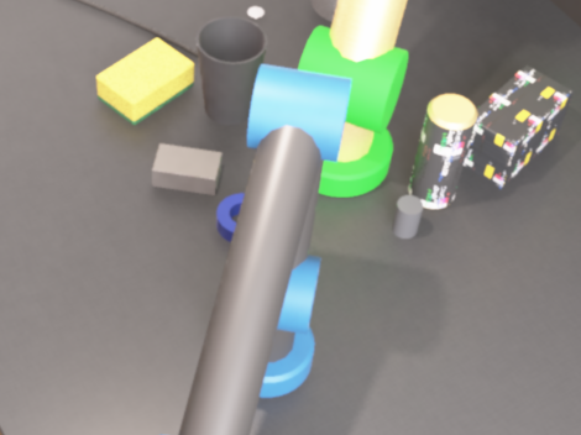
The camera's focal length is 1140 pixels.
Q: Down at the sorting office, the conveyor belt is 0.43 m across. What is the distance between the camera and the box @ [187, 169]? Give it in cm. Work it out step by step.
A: Real span: about 7.6 cm
Opposite edges: (153, 164), (219, 174)
Span in pixels = sqrt((219 - 153)^2 + (174 - 164)^2) = 67 px
Distance = focal length * real span / span in pixels = 1140 * 7.6 / 67 = 129.3 cm
